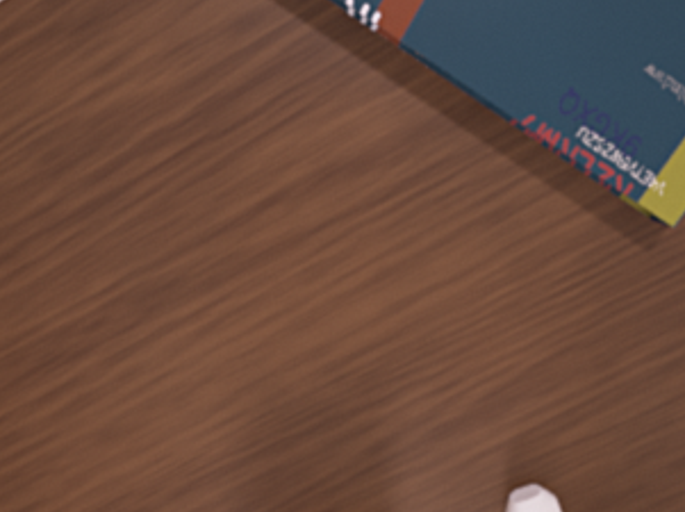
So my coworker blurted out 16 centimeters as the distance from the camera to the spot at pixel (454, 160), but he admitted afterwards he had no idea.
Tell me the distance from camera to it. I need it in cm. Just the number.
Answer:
22
